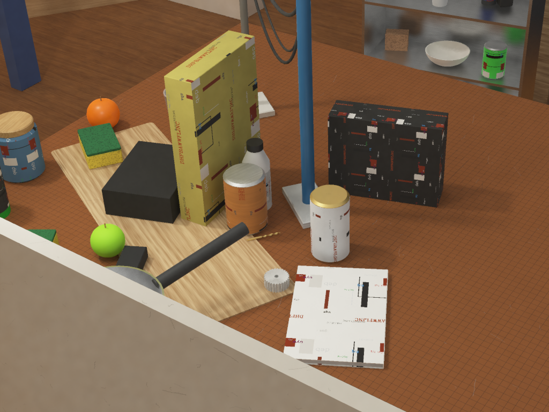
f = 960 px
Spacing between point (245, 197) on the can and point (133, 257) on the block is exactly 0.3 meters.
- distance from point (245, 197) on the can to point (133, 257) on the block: 0.3 meters
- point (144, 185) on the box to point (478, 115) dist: 1 meter
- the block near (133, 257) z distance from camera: 2.2 meters
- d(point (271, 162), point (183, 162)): 0.4 meters
